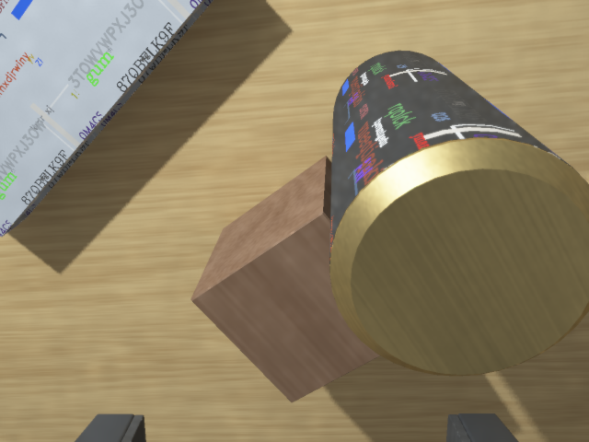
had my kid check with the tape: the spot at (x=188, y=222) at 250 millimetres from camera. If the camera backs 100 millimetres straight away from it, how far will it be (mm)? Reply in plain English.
That would be 350 millimetres.
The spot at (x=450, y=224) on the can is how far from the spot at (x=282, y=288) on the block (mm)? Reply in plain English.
Measured point to point, the spot at (x=282, y=288) on the block and the spot at (x=450, y=224) on the can are 104 millimetres apart.
